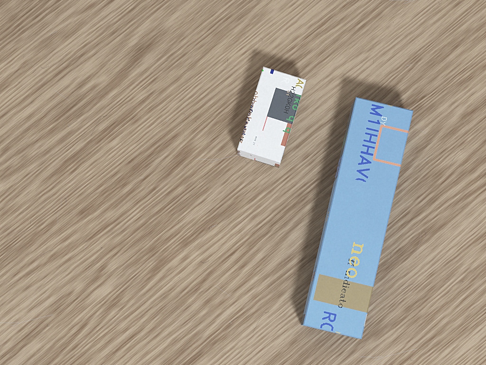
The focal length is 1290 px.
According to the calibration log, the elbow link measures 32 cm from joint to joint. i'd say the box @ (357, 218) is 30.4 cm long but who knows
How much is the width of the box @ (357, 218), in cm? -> 4.5
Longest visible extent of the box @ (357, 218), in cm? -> 17.4
